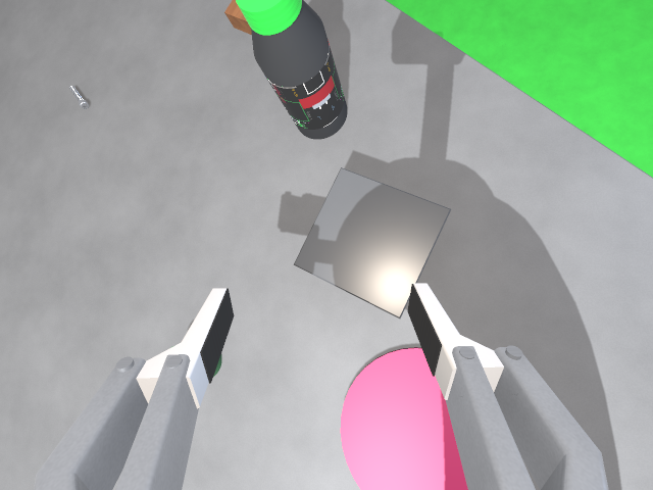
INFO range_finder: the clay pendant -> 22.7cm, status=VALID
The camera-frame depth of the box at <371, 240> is 17.8cm.
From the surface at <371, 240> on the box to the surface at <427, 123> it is 10.9cm.
